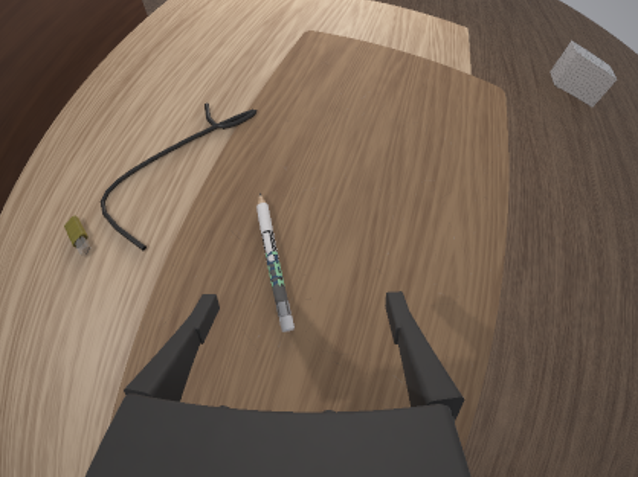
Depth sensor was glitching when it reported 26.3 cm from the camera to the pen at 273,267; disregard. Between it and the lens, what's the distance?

22.6 cm

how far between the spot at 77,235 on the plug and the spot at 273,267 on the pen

19.7 cm

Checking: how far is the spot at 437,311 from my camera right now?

22.5 cm

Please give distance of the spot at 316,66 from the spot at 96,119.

27.8 cm

